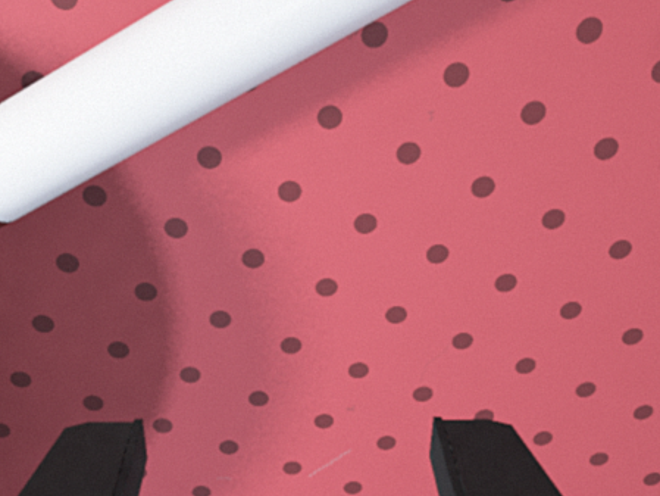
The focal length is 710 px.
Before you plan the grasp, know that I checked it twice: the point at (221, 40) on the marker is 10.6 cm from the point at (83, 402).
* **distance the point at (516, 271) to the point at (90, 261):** 9.7 cm
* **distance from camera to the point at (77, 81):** 11.9 cm
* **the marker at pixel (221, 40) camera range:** 11.5 cm
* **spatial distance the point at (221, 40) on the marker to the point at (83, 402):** 10.6 cm
